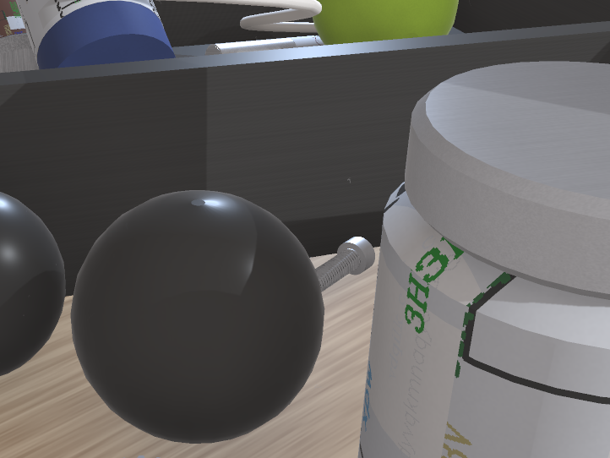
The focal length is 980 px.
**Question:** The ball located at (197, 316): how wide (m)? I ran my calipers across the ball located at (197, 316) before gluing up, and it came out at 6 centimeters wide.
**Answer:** 0.06

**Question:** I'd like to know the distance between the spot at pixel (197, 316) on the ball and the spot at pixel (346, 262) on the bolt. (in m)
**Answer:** 0.115

